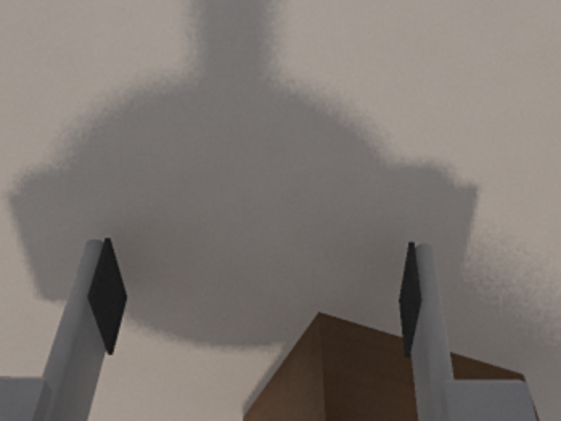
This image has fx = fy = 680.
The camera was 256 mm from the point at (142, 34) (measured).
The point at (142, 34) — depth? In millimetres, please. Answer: The range from the camera to the point at (142, 34) is 256 mm.
